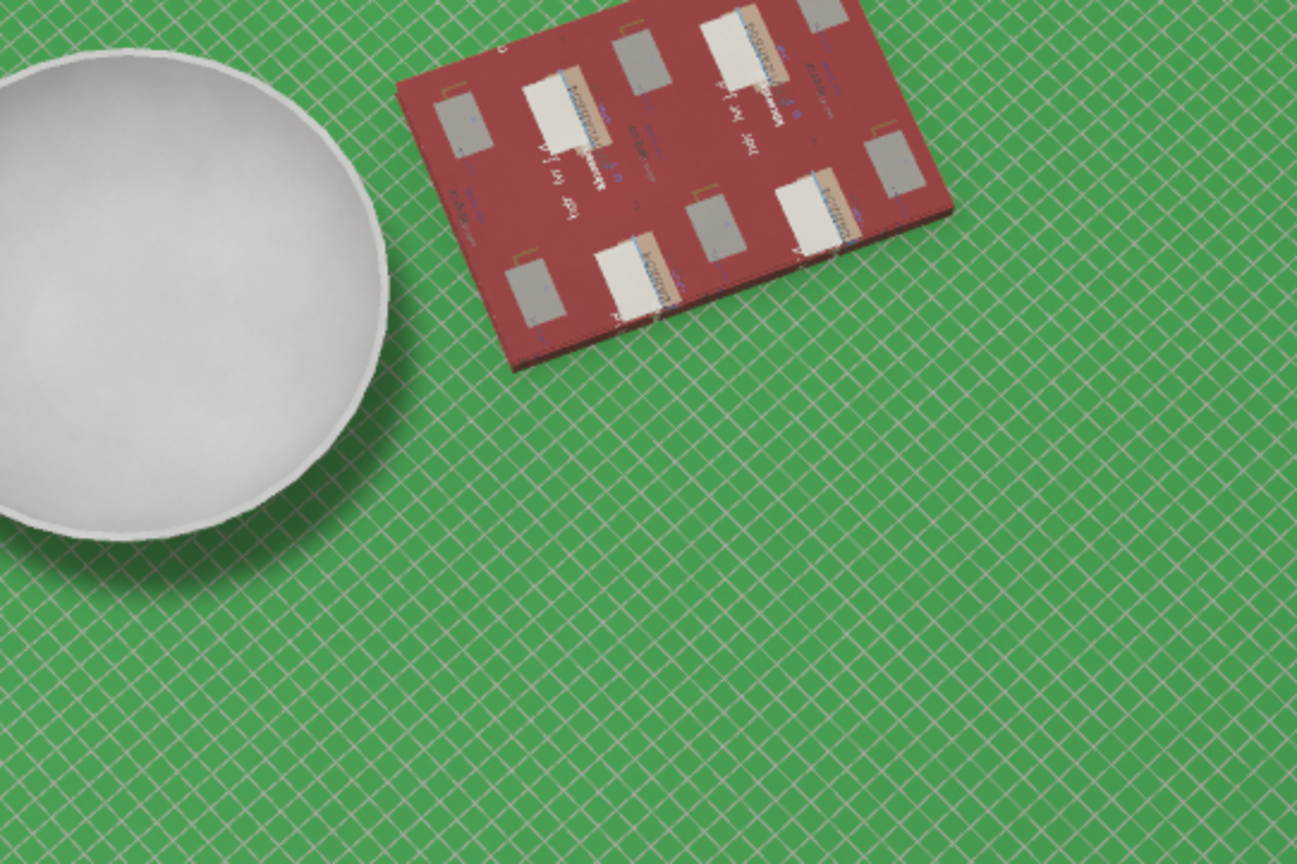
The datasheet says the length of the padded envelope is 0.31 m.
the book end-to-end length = 0.18 m.
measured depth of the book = 1.65 m.
